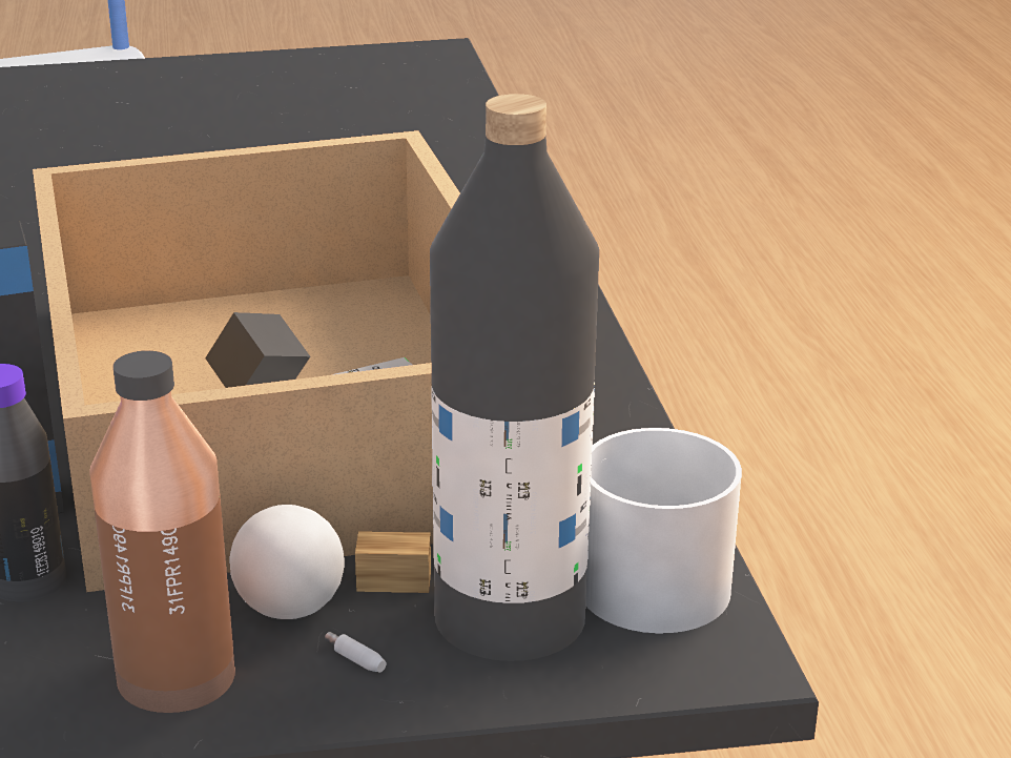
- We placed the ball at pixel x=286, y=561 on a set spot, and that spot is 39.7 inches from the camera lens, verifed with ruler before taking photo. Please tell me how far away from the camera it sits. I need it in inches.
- 39.7 inches
